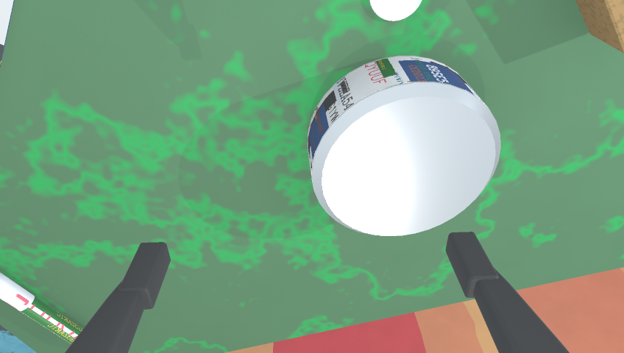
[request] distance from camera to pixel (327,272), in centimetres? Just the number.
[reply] 27.6
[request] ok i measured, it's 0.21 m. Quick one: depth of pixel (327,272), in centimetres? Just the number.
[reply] 21
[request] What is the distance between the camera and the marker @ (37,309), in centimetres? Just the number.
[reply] 19.9
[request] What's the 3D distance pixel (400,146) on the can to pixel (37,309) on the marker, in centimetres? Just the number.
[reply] 18.7
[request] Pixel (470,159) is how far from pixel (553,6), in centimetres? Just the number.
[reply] 5.7
